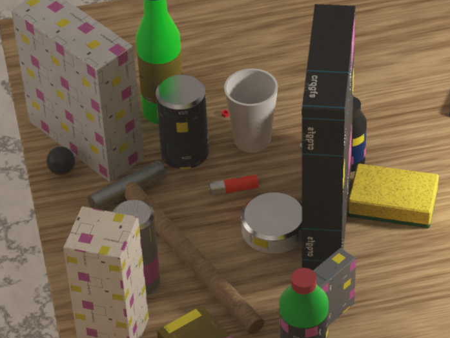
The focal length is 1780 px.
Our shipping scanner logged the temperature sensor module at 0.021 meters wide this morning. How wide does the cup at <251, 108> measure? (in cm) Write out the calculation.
Depth: about 239.4 cm
Edges: (228, 110), (274, 110)
Apparent size = 274 - 228 = 46 px
Physical size = depth * apparent size / focal length = 239.4 * 46 / 1780 = 6.2 cm
